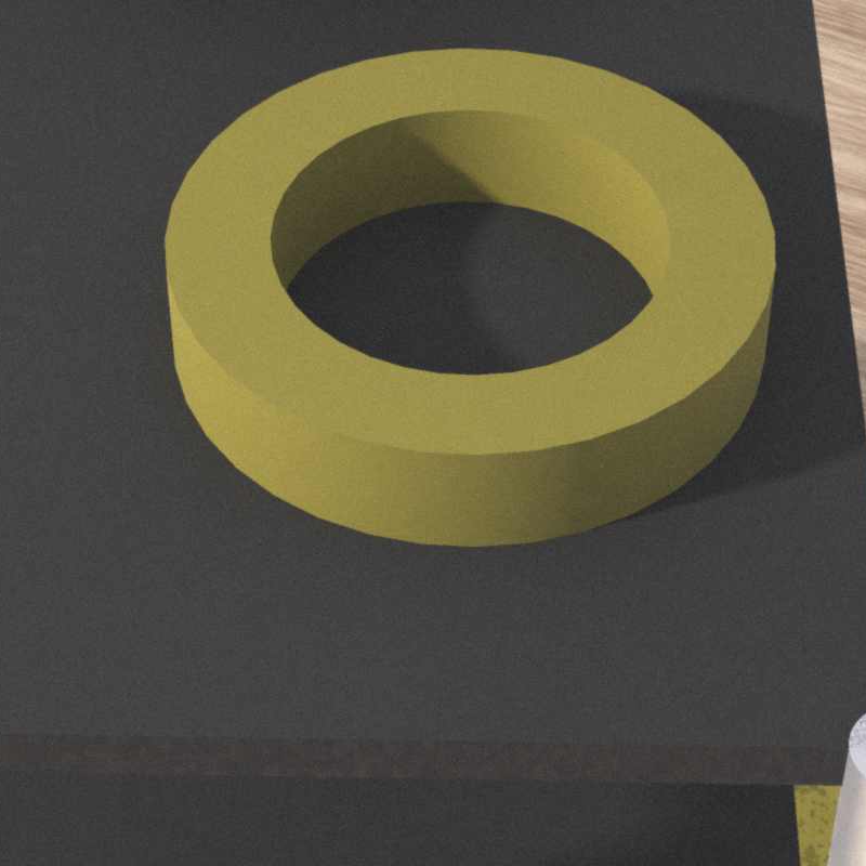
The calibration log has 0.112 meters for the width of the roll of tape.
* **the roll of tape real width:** 0.112 meters
